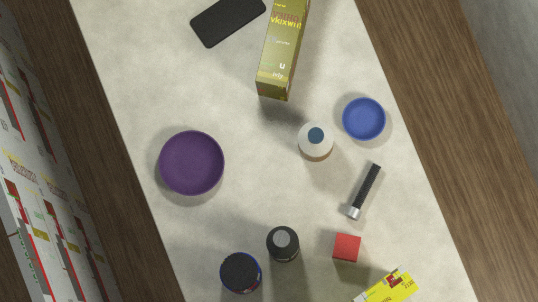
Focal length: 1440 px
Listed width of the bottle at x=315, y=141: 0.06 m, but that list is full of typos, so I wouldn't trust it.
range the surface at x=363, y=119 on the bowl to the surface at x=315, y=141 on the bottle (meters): 0.18
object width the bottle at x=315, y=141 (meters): 0.07
